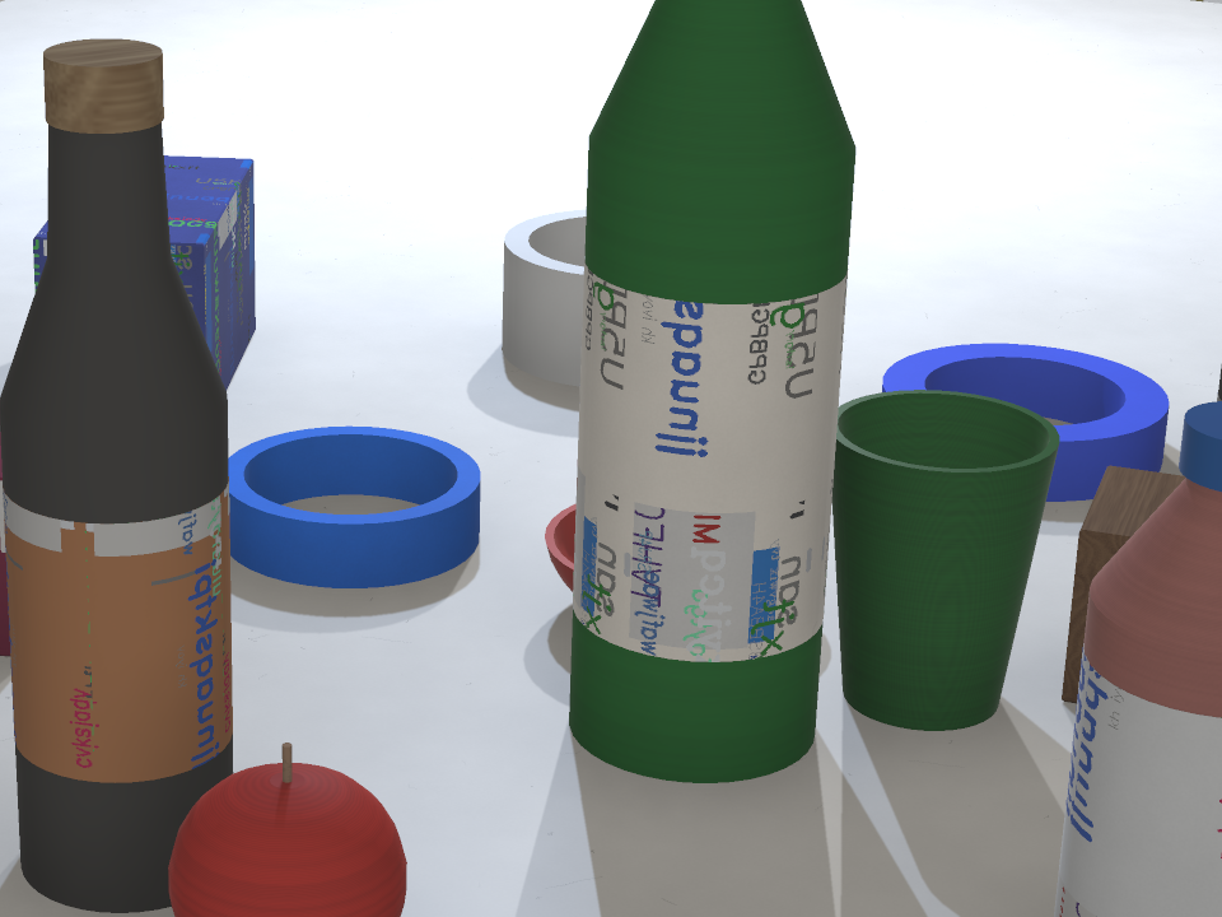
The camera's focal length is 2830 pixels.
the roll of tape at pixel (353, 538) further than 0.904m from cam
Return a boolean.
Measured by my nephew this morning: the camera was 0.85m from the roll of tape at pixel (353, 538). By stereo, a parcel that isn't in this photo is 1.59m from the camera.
False

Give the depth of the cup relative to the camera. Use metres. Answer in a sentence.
The cup has a depth from the camera of 0.746m.

